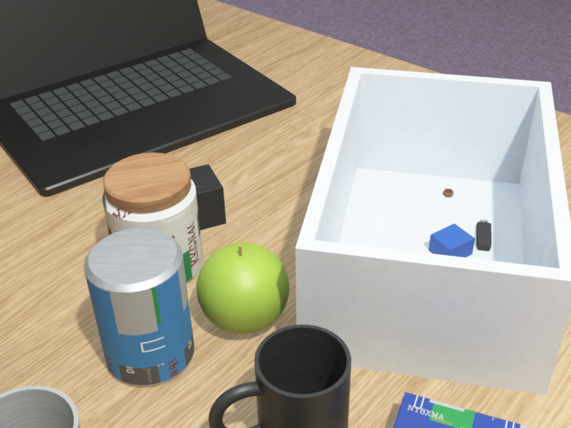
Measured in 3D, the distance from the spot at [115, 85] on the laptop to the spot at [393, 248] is 463 mm.
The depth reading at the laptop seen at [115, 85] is 1005 mm.
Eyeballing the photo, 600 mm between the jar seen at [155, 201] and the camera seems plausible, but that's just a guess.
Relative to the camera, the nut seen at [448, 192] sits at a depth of 817 mm.
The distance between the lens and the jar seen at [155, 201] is 646 mm.
